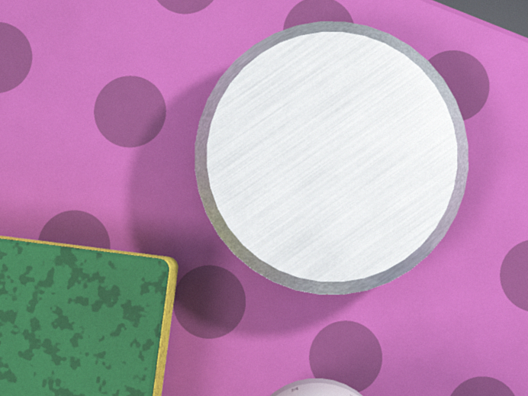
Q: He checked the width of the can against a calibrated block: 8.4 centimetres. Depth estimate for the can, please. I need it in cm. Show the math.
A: Actual span ~ 8.4 cm (from the question)
Edges: (194, 157), (468, 157)
Apparent span = 468 - 194 = 274 px
Focal length ~ 1290 px
Distance = focal length * actual span / apparent span = 1290 * 8.4 / 274 = 39.5 cm
